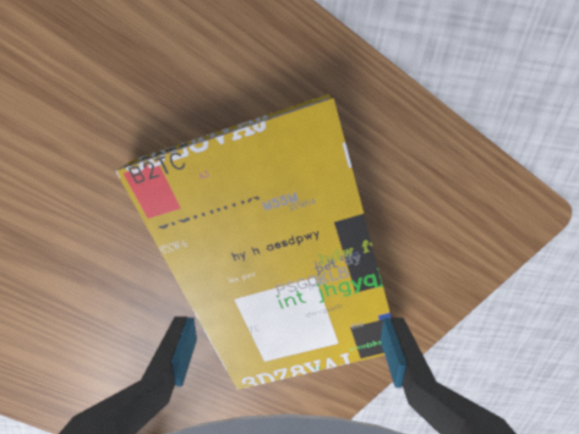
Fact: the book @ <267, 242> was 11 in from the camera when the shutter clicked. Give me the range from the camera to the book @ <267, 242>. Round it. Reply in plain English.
Along the camera's viewing axis, the book @ <267, 242> is 11 in out.

